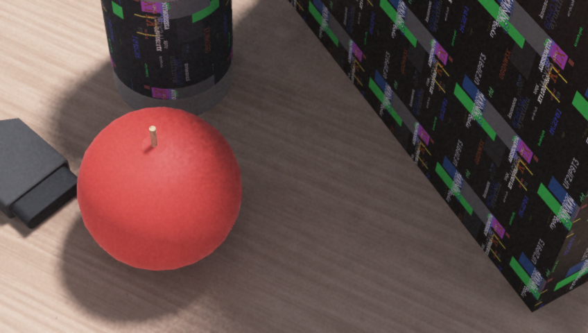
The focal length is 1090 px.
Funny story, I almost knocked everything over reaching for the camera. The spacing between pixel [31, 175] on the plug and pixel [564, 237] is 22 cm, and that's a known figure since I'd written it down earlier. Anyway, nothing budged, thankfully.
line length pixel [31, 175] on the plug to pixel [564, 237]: 22 cm
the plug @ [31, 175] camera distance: 45.9 cm
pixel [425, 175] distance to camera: 47.7 cm
